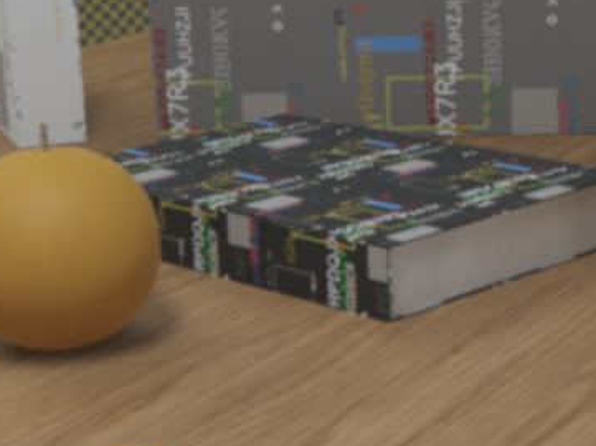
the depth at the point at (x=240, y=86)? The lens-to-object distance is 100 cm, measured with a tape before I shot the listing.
100 cm.
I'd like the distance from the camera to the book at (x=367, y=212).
73.7 cm.
